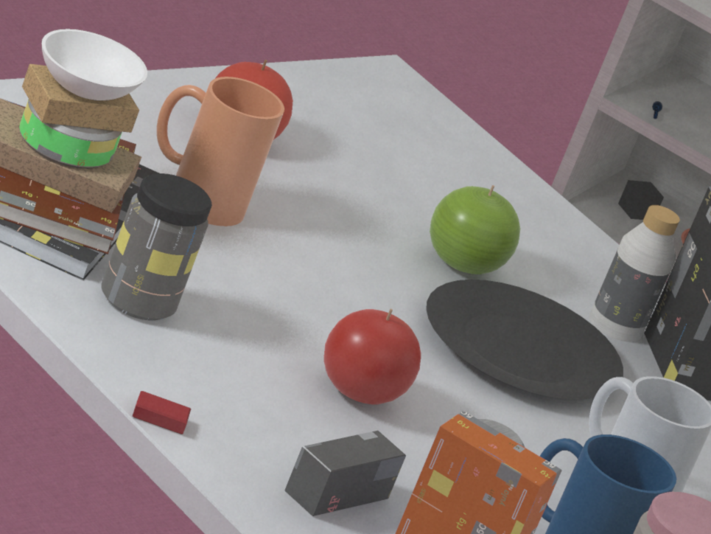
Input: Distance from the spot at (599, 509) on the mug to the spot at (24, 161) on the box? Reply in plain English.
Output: It comes to 0.6 meters.
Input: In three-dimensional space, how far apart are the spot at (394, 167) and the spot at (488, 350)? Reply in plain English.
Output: I'd say 0.32 meters.
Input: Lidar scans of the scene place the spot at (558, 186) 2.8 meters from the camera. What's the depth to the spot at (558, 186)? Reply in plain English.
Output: It's 2.8 meters away.
